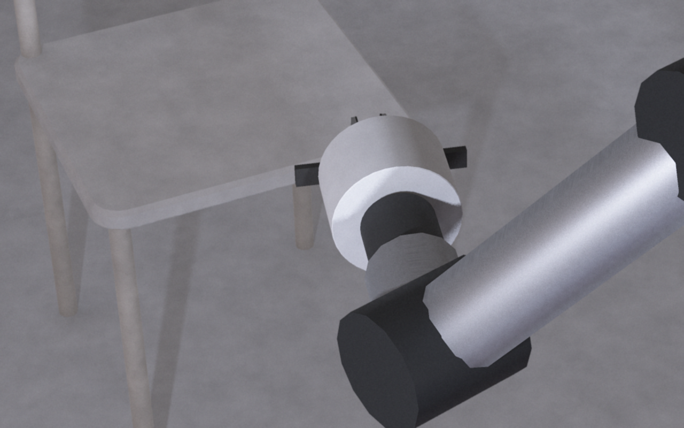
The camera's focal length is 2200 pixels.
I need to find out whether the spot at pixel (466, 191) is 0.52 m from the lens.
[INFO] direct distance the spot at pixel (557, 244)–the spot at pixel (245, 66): 1.79 m.
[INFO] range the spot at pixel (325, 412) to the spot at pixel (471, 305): 1.86 m.
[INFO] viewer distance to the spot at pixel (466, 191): 3.49 m.
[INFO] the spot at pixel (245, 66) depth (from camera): 2.96 m.
